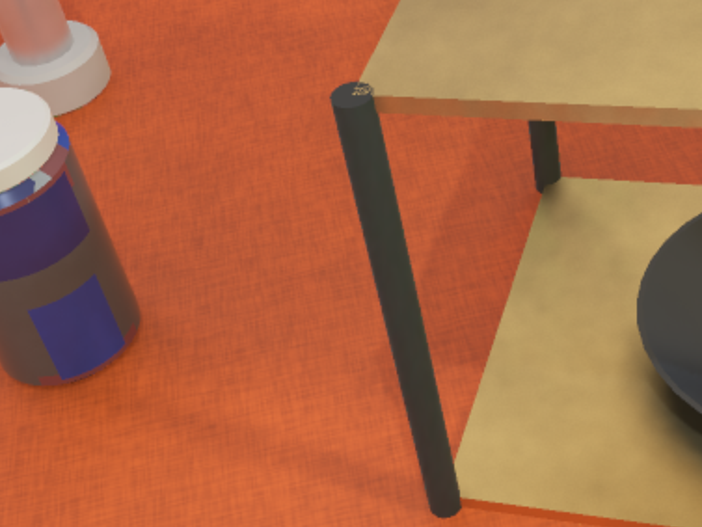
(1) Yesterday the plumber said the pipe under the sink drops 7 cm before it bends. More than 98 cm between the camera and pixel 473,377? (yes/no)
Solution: No
